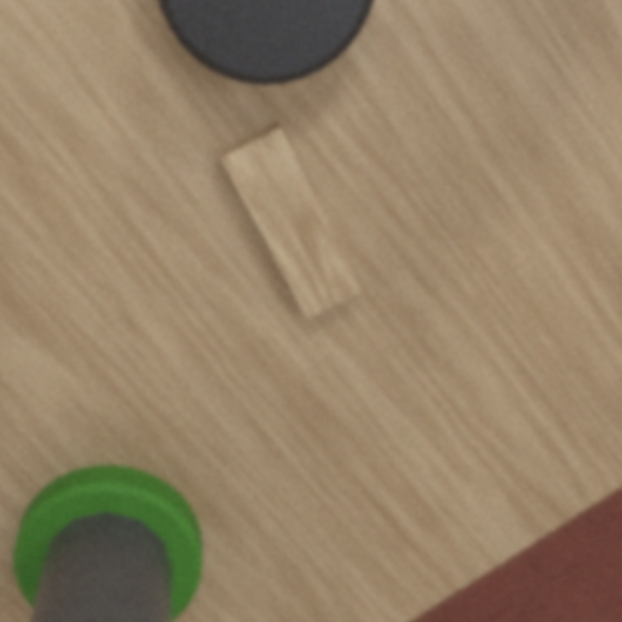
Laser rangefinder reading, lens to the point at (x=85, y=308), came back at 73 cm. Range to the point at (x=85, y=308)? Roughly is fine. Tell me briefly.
The z-distance from the camera to the point at (x=85, y=308) is 73 cm.
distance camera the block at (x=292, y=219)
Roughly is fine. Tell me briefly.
The camera is separated from the block at (x=292, y=219) by 70 cm.
